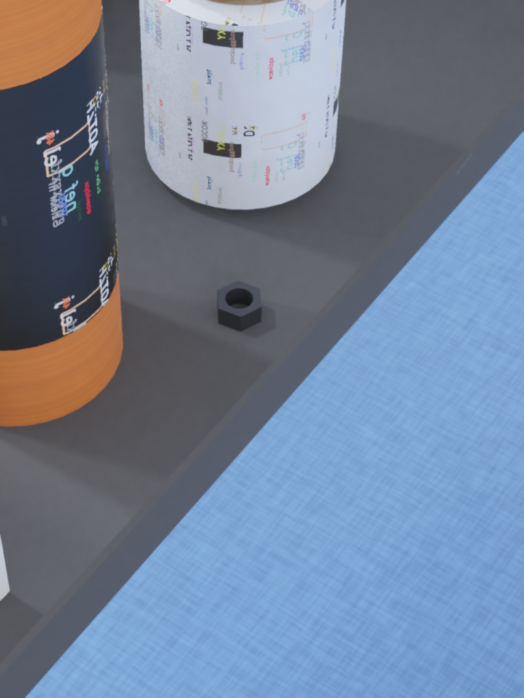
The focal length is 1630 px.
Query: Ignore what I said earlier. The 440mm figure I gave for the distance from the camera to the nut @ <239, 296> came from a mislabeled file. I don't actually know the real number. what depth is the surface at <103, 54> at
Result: 495mm
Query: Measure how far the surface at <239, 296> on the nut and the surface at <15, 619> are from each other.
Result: 156mm
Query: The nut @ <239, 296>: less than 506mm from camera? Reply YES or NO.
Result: NO
